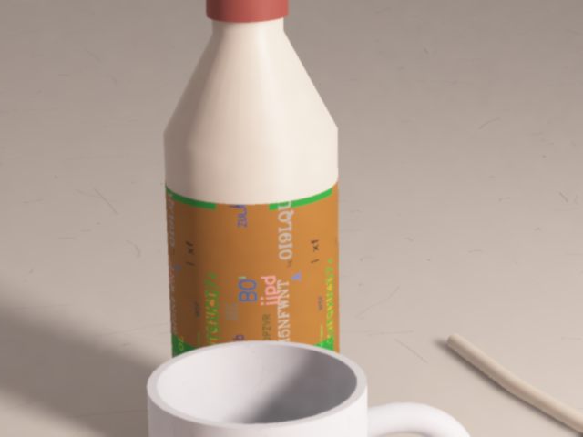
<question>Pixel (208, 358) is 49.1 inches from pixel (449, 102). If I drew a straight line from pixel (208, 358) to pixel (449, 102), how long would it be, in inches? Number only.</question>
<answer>49.1</answer>
